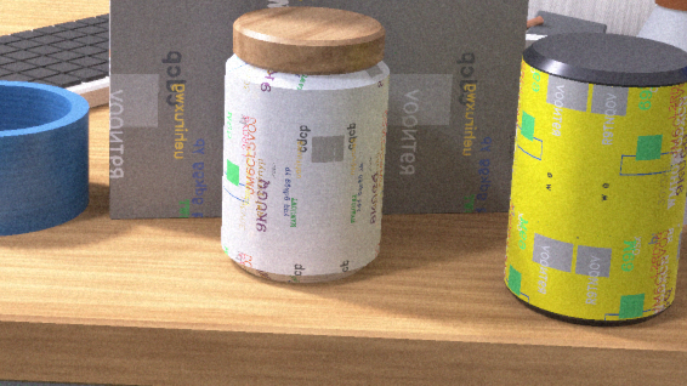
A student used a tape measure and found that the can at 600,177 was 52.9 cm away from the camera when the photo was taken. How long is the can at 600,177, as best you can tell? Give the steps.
Depth = 52.9 cm (your figure)
Endpoints: (582, 325), (614, 34)
Size in pixels = √((614 − 582)² + (325 − 34)²) = 293 px
Focal length ≈ 1460 px
Real size = depth × size in pixels / focal length = 52.9 × 293 / 1460 = 10.6 cm
